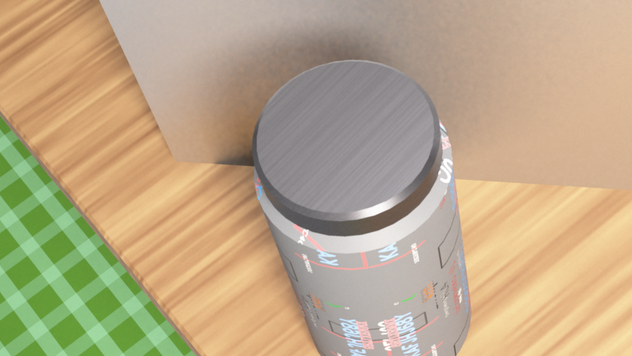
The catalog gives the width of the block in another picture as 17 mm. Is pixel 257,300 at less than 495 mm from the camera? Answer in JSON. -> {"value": false}
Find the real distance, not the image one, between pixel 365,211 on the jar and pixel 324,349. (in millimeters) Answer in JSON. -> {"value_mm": 129}
